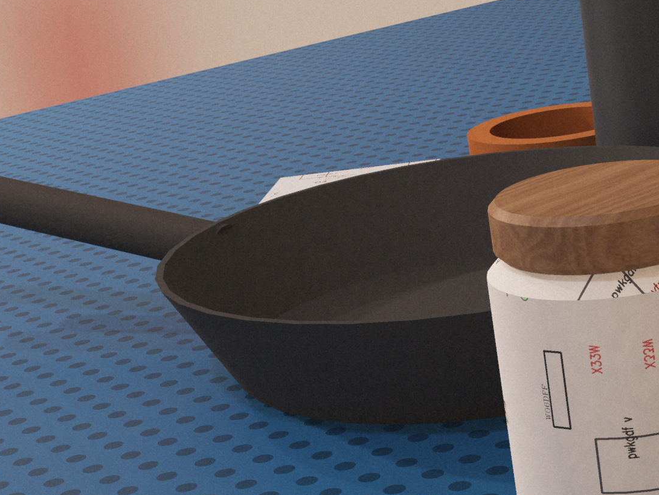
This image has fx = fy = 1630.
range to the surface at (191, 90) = 1398 millimeters
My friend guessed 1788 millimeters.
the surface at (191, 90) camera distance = 1398 millimeters
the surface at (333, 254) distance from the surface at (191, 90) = 702 millimeters
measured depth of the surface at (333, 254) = 720 millimeters
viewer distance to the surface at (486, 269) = 708 millimeters
